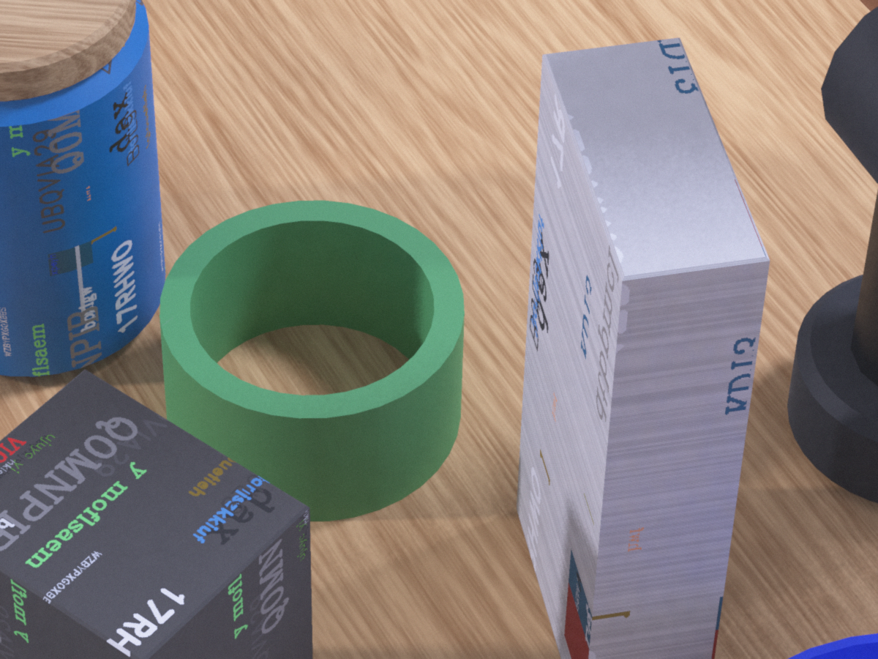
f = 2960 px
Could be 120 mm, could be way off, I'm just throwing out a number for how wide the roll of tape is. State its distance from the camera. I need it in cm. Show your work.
True size ~ 9.3 cm
Endpoints: (162, 361), (462, 361)
Size in pixels = 462 - 162 = 300 px
Distance = focal length * true size / size in pixels = 2960 * 9.3 / 300 = 91.8 cm
